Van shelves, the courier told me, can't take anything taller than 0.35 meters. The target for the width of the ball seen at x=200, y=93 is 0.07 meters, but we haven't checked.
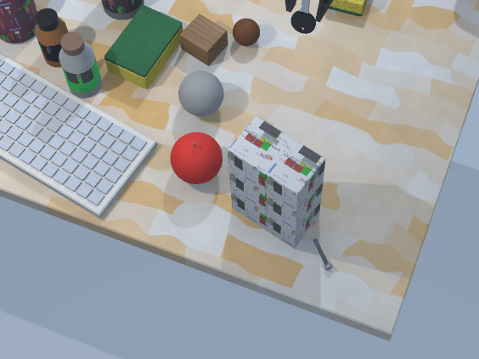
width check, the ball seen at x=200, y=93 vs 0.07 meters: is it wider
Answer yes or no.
no
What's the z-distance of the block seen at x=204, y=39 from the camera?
1.33 meters
